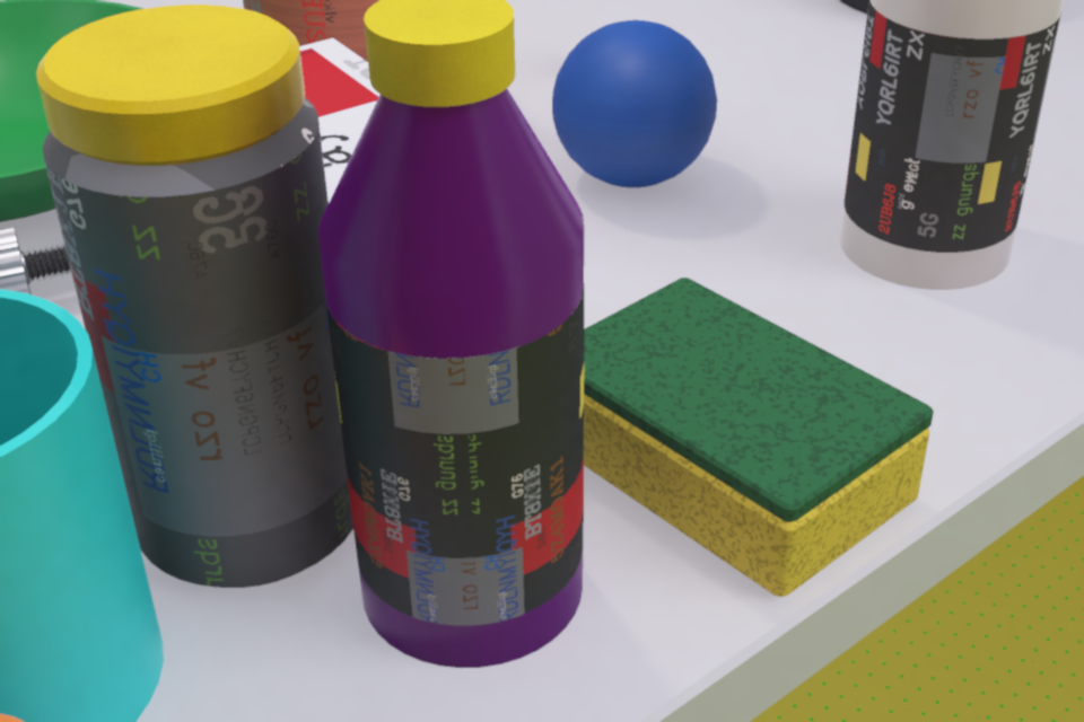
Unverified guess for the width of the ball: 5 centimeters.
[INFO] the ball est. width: 6 centimeters
